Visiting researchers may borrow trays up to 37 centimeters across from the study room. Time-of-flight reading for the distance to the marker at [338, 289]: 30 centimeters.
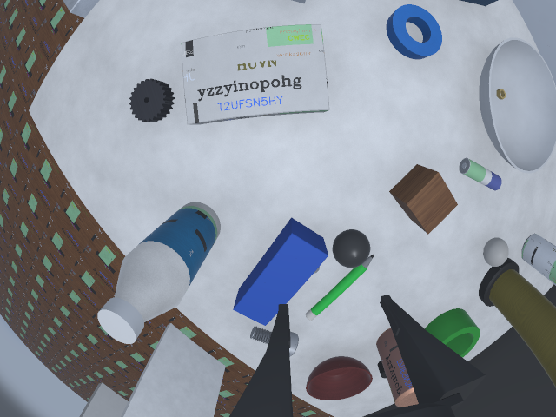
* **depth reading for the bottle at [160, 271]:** 16 centimeters.
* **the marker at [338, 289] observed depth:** 30 centimeters.
